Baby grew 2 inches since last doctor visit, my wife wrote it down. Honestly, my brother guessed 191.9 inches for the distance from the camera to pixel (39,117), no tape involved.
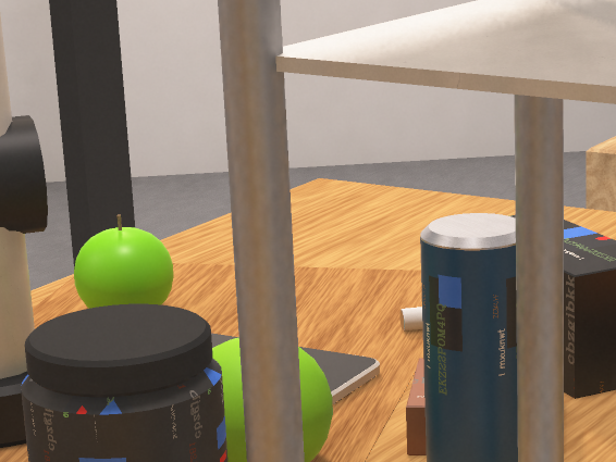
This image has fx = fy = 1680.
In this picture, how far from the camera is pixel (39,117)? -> 171.1 inches
